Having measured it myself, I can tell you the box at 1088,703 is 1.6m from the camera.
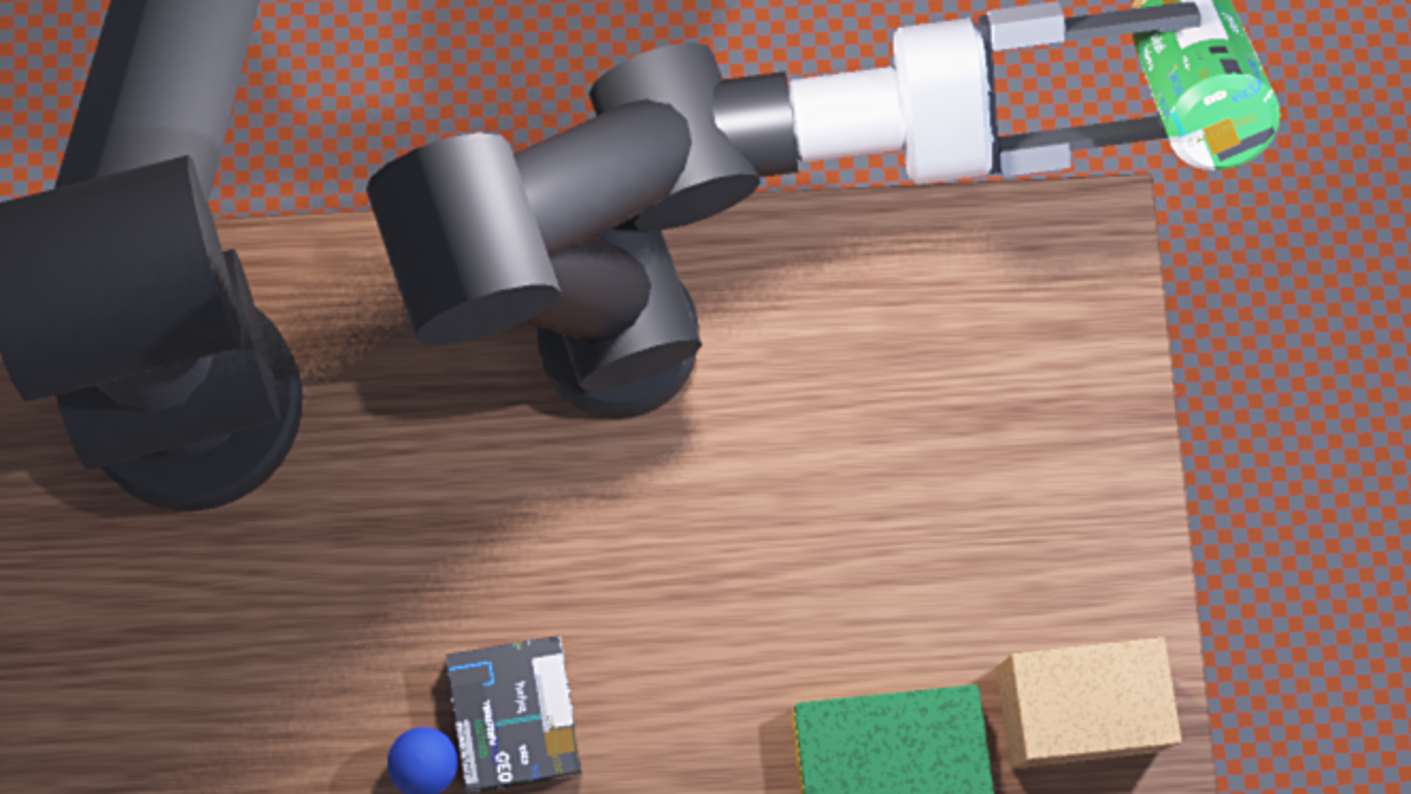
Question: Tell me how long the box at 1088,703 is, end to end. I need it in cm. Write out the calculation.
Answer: Depth ≈ 160.0 cm (from the question)
Edges: (1003, 712), (1172, 693)
Span in pixels = √((1172 - 1003)² + (712 - 693)²) = 170 px
Focal length ≈ 2510 px
Actual span = depth × span in pixels / focal length = 160.0 × 170 / 2510 = 10.8 cm
